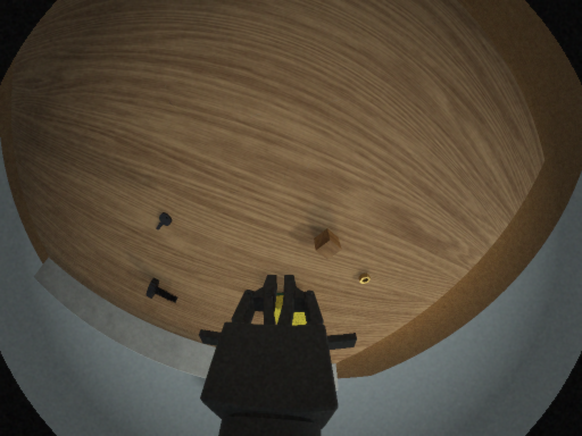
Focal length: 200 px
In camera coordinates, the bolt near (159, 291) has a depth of 35.5 centimetres.
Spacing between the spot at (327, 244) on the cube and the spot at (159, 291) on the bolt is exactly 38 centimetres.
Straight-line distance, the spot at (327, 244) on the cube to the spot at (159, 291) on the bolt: 38 centimetres.
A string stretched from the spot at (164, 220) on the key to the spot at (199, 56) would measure 24.6 centimetres.
